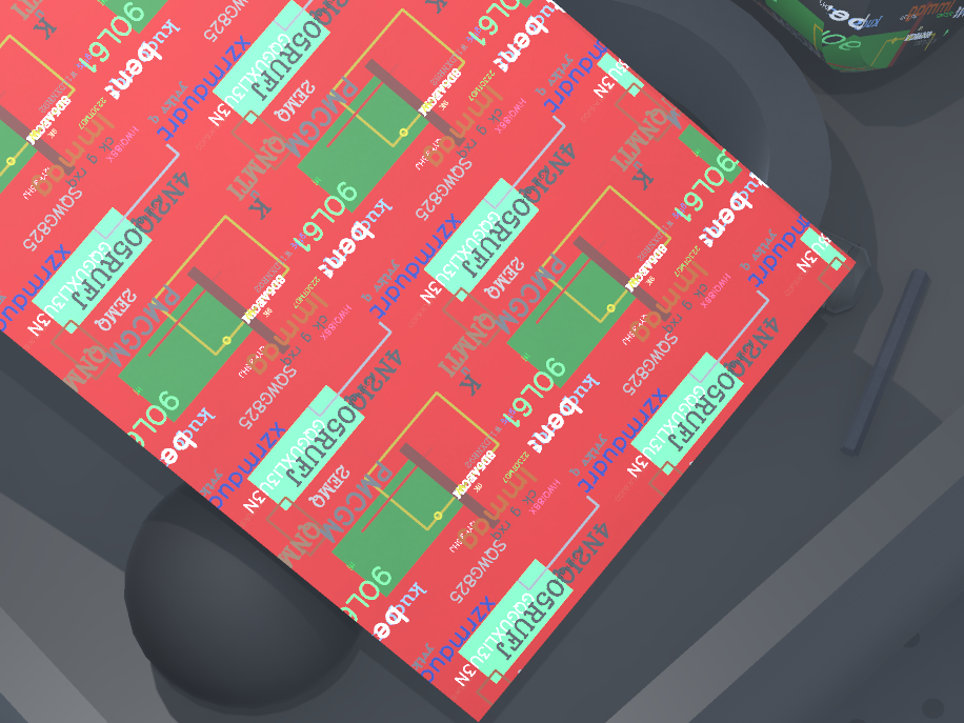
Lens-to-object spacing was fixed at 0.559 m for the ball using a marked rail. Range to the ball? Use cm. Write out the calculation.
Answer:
Distance from the camera ≈ 55.9 cm (as stated)
So the depth is 55.9 cm.
